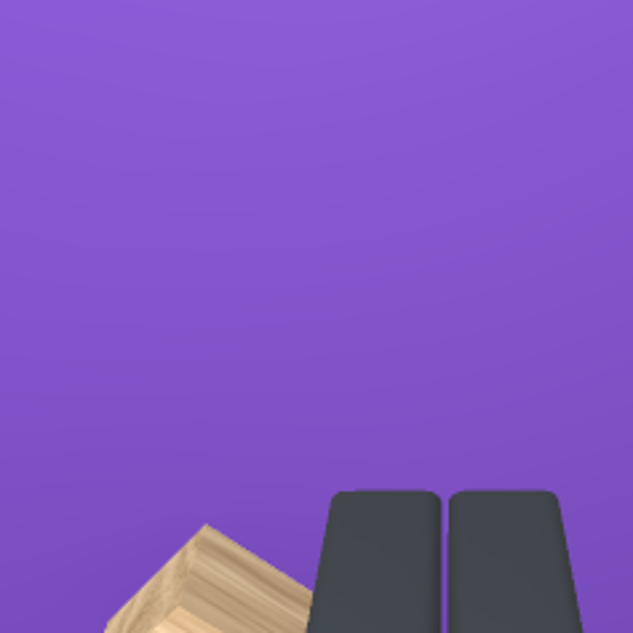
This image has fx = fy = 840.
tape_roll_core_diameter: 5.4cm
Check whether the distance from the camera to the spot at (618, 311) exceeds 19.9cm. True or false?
False
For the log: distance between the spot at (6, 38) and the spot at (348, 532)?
10.7cm
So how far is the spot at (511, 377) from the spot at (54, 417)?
9.5cm
